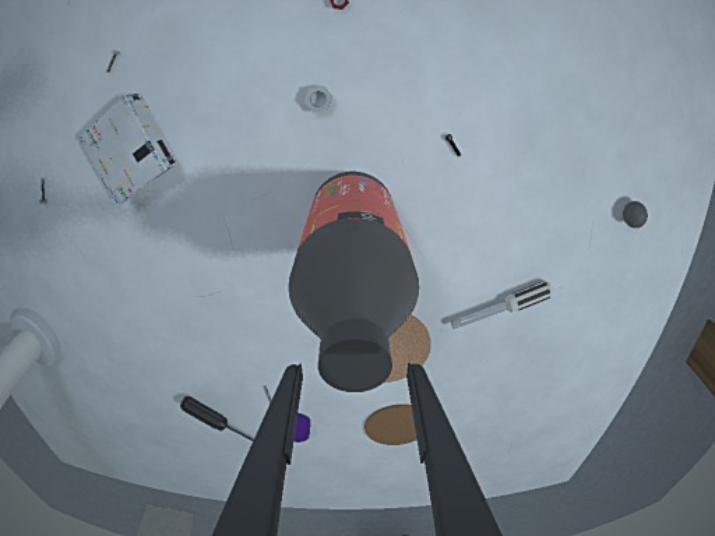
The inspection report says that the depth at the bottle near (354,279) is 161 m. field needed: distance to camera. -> That 161 m doesn't fit this picture. I'd estimate 161mm.
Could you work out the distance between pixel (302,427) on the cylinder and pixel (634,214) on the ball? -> roughly 441mm
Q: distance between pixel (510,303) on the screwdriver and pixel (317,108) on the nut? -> roughly 253mm
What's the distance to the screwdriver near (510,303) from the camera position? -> roughly 337mm
